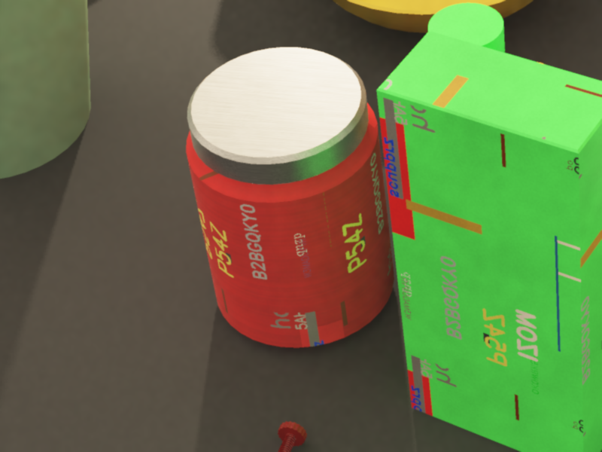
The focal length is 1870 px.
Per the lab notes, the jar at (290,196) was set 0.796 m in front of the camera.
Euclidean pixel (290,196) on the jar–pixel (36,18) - 0.191 m
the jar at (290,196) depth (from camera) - 0.796 m
